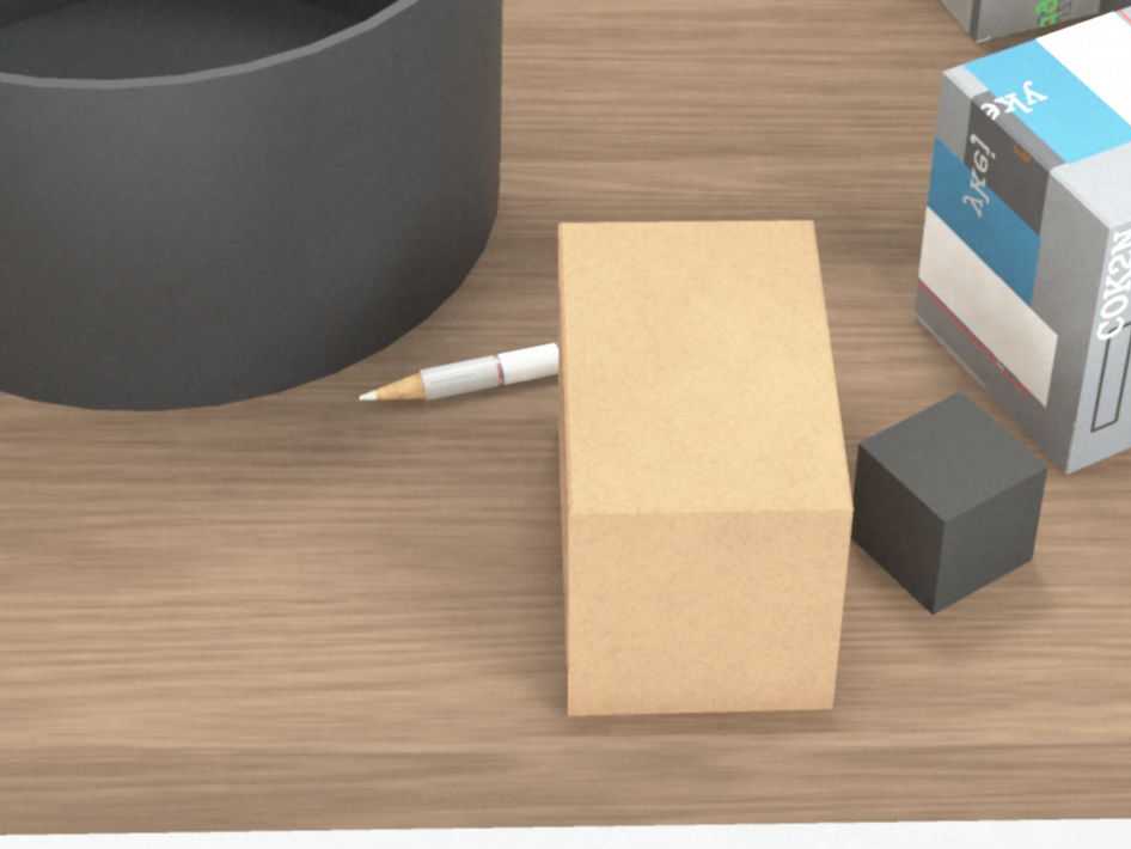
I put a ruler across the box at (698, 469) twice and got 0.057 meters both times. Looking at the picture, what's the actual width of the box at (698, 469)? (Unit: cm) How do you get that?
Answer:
Real span ≈ 5.7 cm (given)
Answer: 5.7 cm
